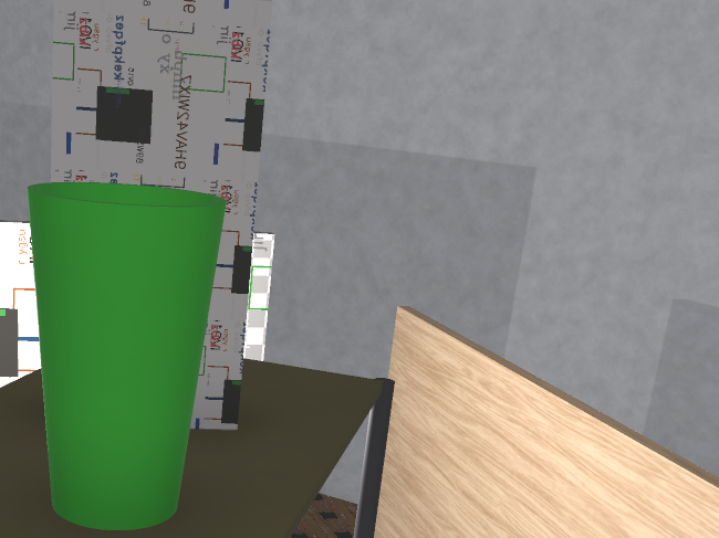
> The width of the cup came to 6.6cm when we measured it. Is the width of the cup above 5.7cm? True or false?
true
